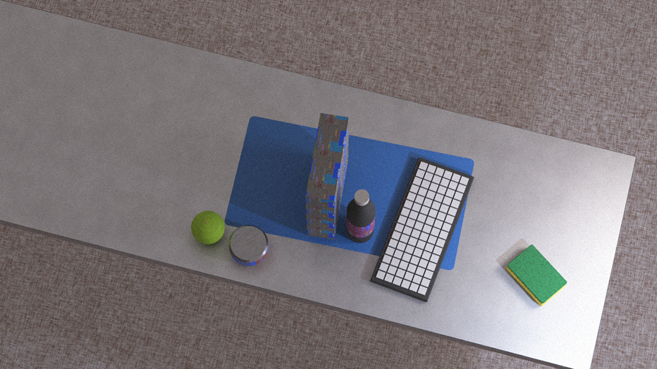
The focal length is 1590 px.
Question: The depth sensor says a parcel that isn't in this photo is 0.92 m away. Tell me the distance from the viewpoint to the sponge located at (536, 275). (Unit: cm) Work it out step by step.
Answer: Physical size ≈ 11.4 cm
Edges: (518, 255), (554, 294)
Size in the image = √((554 − 518)² + (294 − 255)²) = 53 px
Depth = focal length × physical size / size in the image = 1590 × 11.4 / 53 = 342.0 cm
